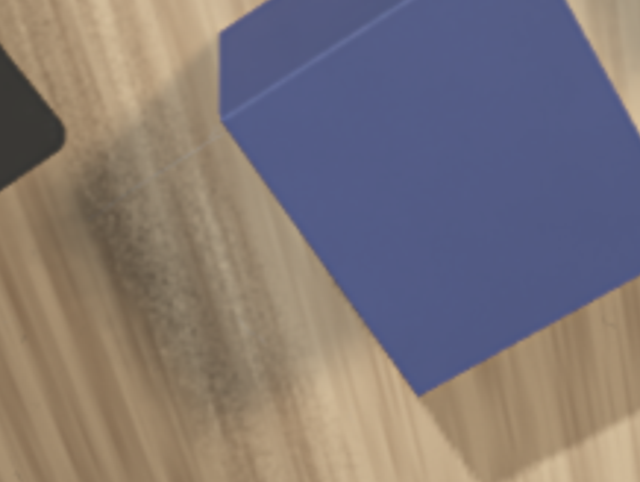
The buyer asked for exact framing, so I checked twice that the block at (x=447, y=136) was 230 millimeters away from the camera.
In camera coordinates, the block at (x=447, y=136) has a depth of 230 millimeters.
